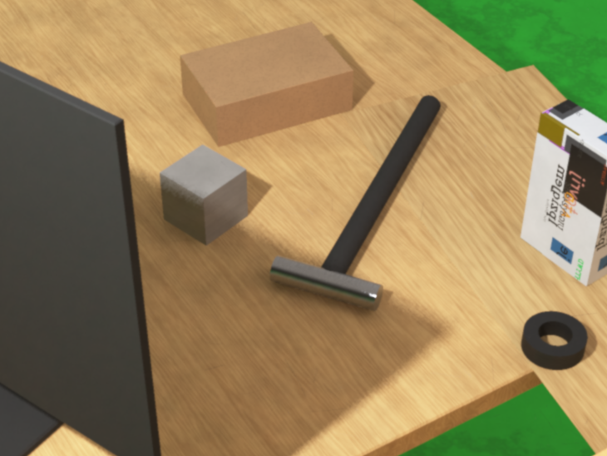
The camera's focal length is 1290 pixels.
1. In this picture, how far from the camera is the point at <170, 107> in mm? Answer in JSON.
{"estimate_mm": 1521}
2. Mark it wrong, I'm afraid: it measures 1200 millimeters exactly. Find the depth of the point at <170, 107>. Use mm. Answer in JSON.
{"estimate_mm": 1200}
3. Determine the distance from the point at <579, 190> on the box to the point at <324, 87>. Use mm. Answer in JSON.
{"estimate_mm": 281}
